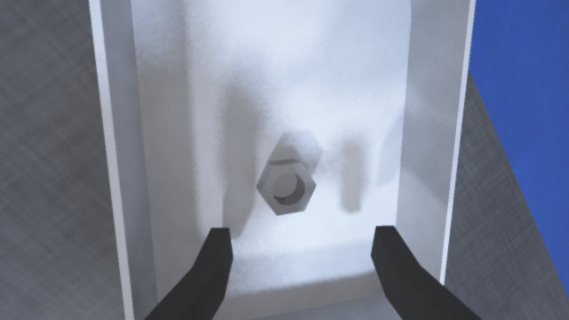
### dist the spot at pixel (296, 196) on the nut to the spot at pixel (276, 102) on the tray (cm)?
~5 centimetres

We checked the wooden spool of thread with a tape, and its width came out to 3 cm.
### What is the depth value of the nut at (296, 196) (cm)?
About 14.1 centimetres.

